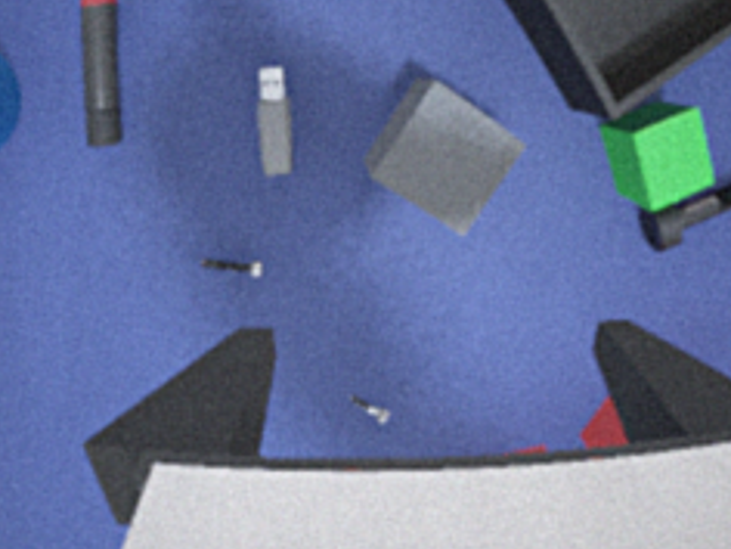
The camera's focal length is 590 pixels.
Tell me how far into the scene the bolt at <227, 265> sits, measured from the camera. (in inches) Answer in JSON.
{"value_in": 9.4}
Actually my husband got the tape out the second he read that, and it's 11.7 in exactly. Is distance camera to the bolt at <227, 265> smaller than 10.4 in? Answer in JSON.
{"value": false}
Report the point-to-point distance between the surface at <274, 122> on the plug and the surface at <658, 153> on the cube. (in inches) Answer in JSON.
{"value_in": 7.3}
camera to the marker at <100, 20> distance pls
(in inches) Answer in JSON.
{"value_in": 9.4}
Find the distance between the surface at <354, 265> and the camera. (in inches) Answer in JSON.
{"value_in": 12.1}
